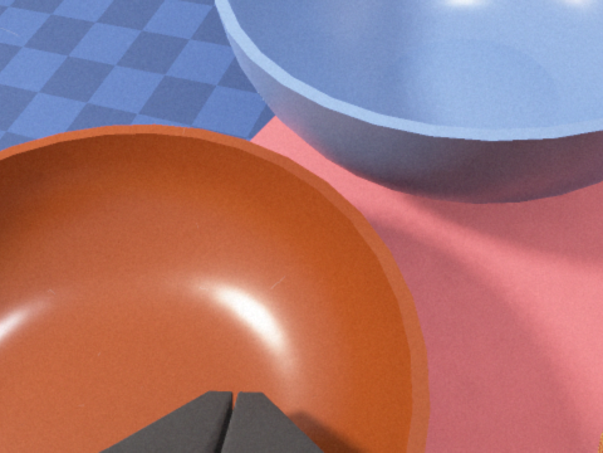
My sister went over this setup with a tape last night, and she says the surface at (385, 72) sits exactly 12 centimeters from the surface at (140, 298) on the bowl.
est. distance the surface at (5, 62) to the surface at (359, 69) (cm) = 14.3
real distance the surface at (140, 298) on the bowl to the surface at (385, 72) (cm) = 12
